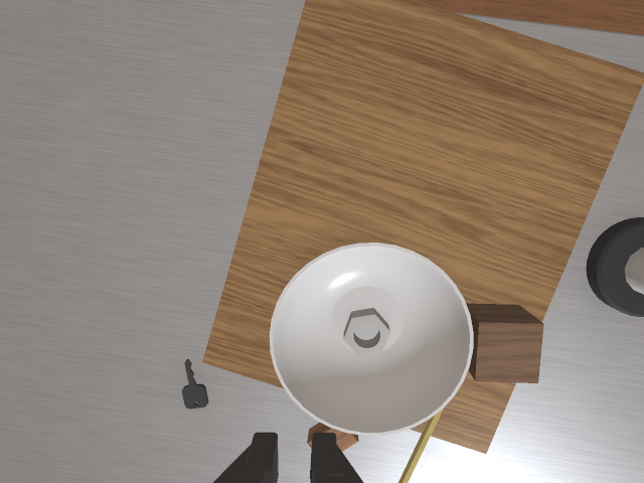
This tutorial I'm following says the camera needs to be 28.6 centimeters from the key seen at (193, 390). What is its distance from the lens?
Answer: 45.3 centimeters.
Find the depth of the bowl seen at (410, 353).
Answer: 42.7 centimeters.
